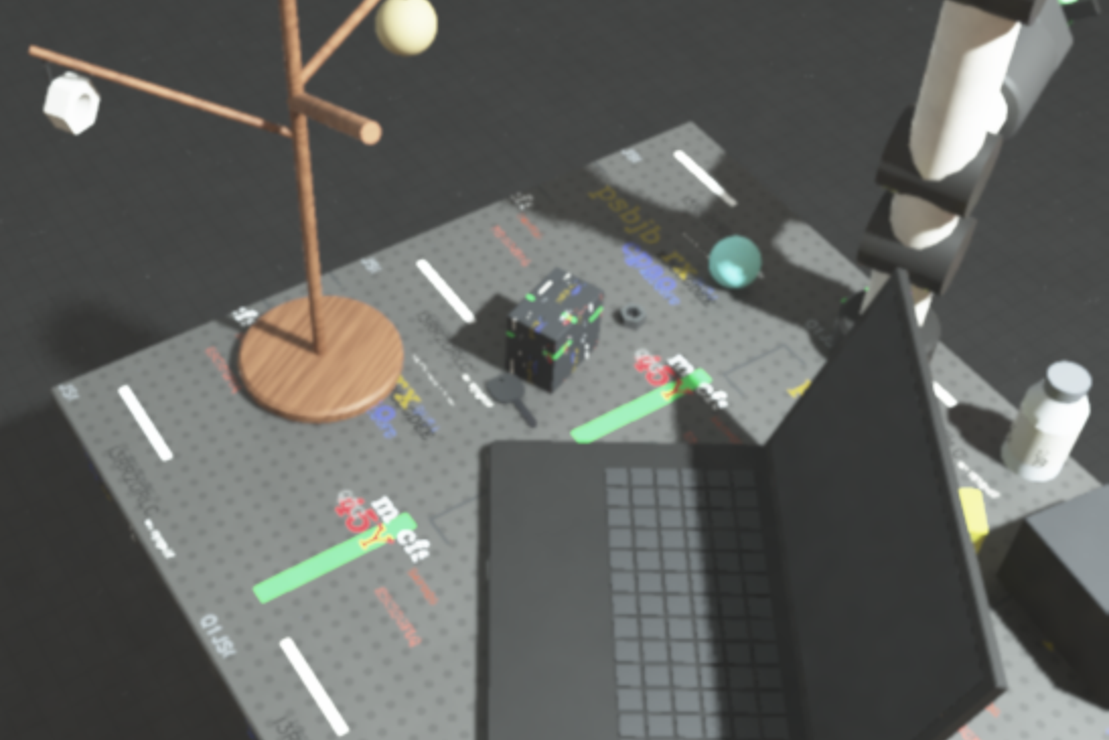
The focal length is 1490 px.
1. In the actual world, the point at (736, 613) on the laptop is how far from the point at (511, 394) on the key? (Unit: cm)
26 centimeters.
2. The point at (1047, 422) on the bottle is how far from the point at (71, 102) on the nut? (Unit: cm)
72.2 centimeters.
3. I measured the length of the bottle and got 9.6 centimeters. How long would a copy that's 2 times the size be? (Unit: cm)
19.2 centimeters.
